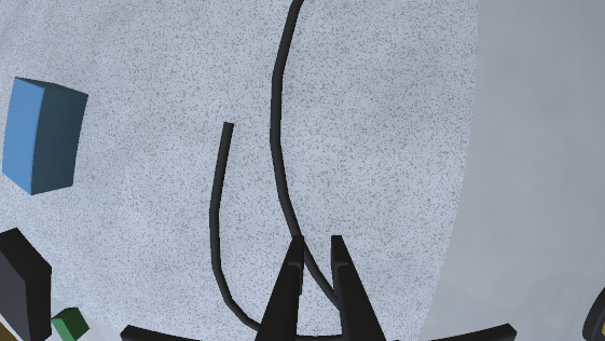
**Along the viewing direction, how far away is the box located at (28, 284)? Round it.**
16 centimeters

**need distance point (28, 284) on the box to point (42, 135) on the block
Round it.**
15 centimeters

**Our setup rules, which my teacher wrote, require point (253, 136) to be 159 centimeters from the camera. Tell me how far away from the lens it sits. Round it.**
17 centimeters

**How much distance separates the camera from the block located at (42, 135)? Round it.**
14 centimeters

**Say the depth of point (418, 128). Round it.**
17 centimeters

